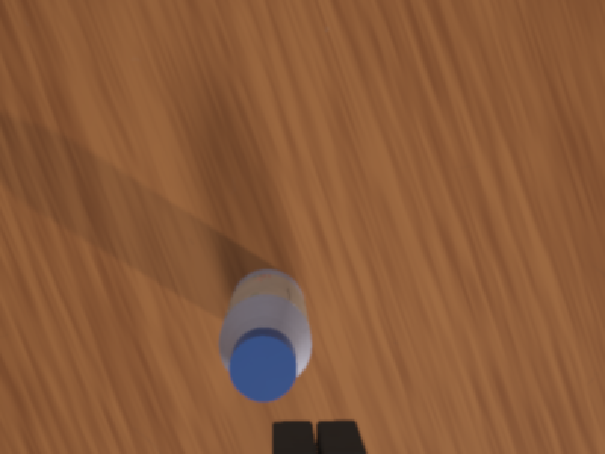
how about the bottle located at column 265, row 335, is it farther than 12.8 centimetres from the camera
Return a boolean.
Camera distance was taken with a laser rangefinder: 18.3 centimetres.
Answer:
True.
